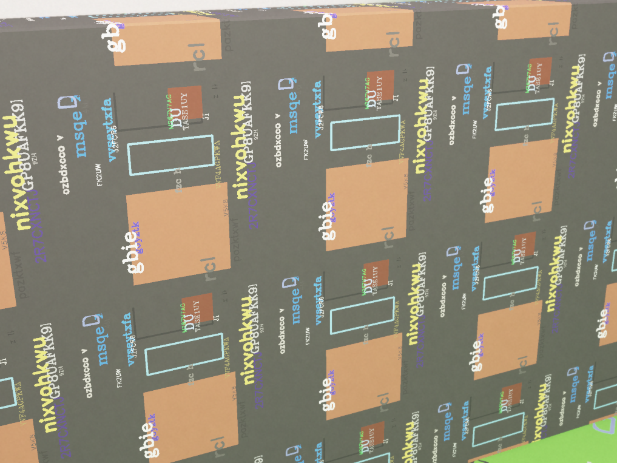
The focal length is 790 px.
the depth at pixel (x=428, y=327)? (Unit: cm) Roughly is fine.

32 centimeters

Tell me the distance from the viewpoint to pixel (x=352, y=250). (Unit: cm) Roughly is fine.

30 centimeters

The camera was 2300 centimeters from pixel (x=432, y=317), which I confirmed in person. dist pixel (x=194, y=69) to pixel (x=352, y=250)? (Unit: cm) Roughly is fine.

9 centimeters

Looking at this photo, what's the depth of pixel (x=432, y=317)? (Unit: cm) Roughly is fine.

2300 centimeters can't be right. It looks like about 32 centimeters.

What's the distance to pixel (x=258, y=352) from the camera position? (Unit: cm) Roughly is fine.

29 centimeters

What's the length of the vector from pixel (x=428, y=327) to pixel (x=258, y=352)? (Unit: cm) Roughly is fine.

8 centimeters

